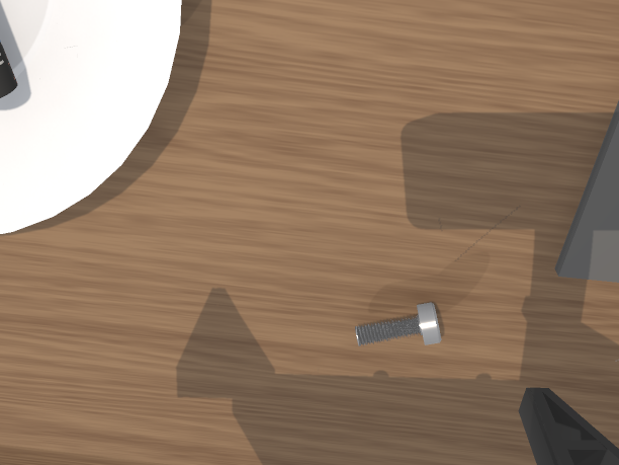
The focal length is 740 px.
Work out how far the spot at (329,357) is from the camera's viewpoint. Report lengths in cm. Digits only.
29.7
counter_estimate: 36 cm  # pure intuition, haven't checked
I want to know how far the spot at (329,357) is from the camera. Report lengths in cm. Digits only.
29.7
